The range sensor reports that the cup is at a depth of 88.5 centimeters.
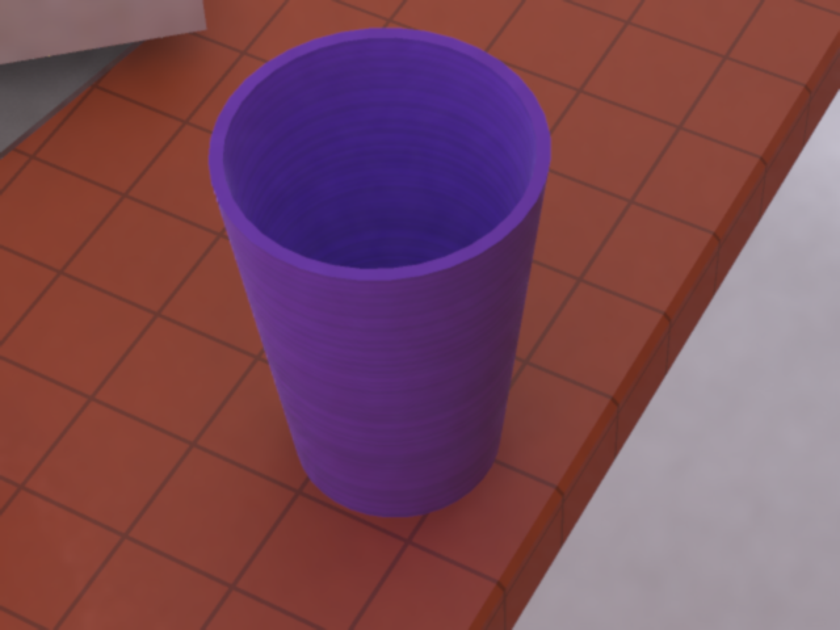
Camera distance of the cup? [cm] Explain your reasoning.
Depth ≈ 88.5 cm (your figure)
There's nothing to calculate: the depth is 88.5 cm.
